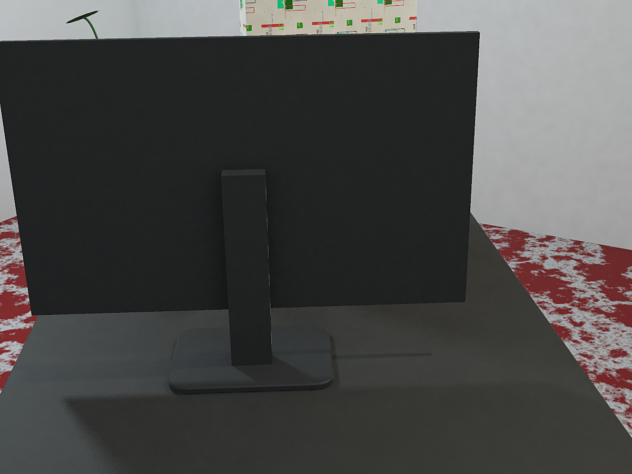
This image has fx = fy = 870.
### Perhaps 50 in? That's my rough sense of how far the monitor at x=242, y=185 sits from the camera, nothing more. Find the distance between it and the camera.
roughly 43 in

